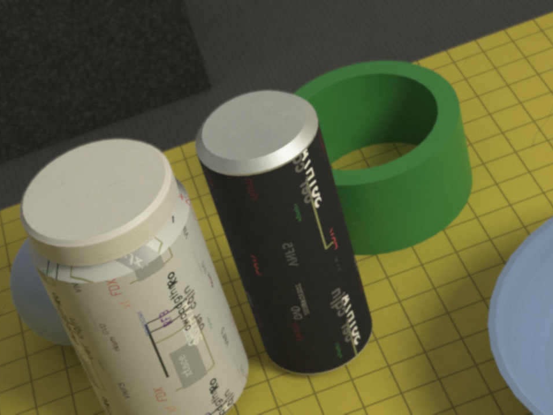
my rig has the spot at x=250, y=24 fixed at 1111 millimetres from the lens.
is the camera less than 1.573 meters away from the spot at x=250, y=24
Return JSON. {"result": true}
